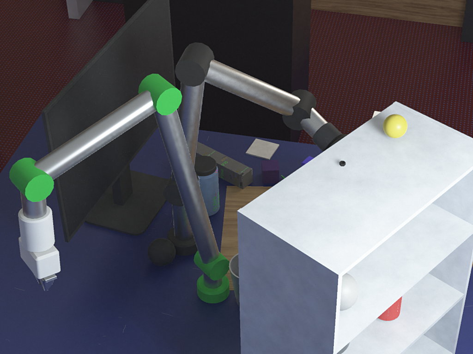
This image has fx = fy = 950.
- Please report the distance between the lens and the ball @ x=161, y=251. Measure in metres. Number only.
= 2.18
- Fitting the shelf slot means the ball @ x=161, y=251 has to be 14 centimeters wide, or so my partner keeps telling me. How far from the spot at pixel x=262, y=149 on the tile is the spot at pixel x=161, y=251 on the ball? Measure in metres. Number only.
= 0.51
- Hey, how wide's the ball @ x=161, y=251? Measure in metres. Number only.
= 0.06
